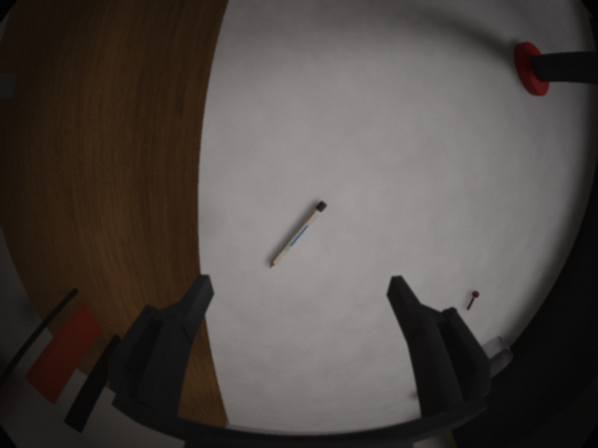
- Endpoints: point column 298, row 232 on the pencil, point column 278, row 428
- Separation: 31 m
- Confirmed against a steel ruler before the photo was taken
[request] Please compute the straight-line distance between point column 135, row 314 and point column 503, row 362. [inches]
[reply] 87.6 inches
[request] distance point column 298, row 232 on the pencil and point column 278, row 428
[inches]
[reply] I think there's been a mix-up: it looks like 31.4 inches, not 31 m.
